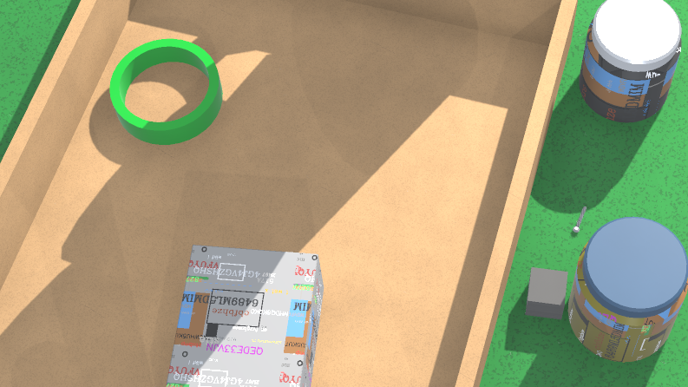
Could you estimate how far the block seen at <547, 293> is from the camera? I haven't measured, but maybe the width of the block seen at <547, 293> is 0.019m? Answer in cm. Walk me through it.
Physical size ≈ 2.8 cm
Opposite edges: (528, 291), (564, 295)
Size in the image = √((564 − 528)² + (295 − 291)²) = 36 px
Focal length ≈ 1320 px
Depth = focal length × physical size / size in the image = 1320 × 2.8 / 36 = 102.7 cm
